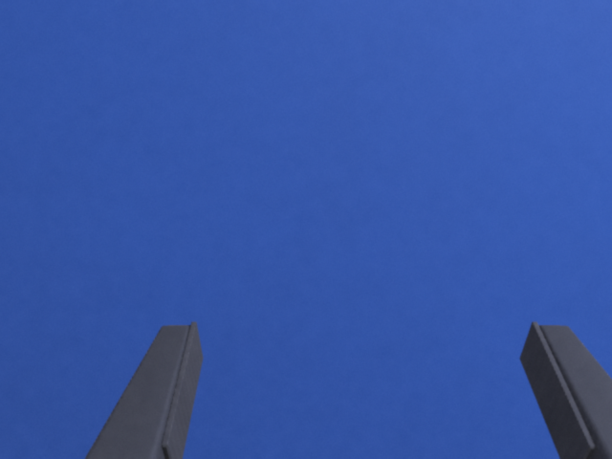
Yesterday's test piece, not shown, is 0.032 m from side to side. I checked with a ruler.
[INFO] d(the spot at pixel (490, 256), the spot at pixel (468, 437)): 0.065 m
